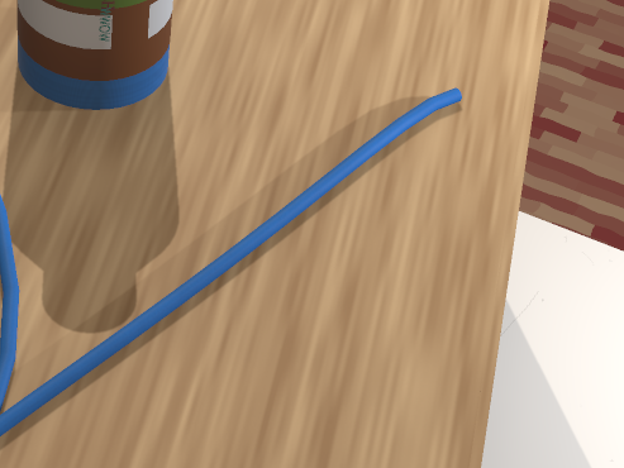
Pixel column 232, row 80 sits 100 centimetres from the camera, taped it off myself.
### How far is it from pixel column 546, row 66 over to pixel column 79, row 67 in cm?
194

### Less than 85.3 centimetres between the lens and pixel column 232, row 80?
No

